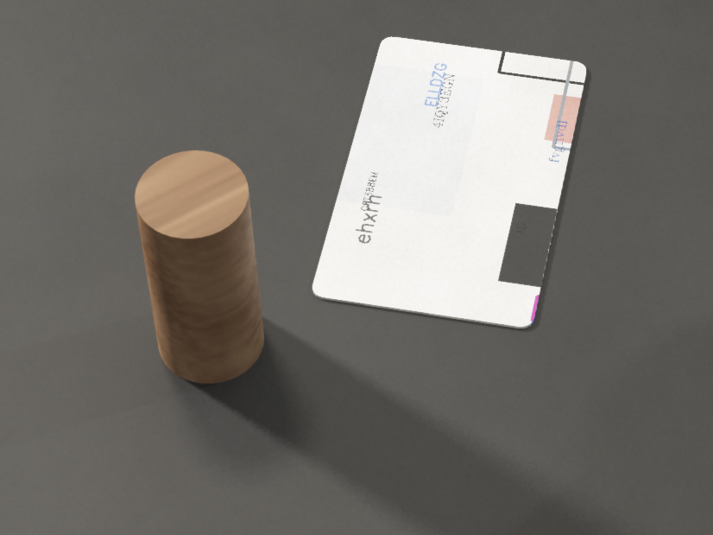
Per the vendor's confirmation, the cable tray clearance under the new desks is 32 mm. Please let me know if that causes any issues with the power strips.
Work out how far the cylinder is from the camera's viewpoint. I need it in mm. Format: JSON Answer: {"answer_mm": 577}
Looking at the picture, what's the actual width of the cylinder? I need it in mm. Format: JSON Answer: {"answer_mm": 25}
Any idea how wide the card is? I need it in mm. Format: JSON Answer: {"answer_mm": 54}
